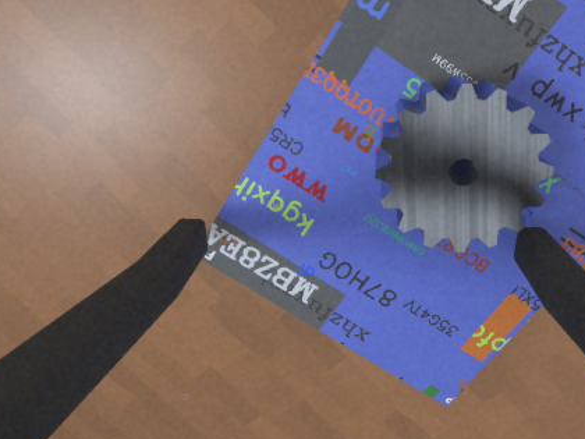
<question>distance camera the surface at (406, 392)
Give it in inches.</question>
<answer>8 inches</answer>
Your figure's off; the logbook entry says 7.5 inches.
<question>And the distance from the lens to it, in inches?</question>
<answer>7.5 inches</answer>
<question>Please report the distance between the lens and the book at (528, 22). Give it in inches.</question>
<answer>4.8 inches</answer>
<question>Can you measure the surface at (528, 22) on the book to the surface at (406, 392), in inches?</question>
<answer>5.7 inches</answer>
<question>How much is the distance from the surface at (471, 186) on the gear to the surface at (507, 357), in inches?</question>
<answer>3.5 inches</answer>
